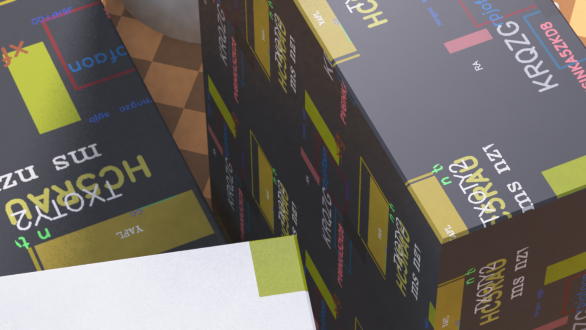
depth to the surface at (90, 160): 0.716 m
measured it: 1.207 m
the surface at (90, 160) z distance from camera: 1.207 m
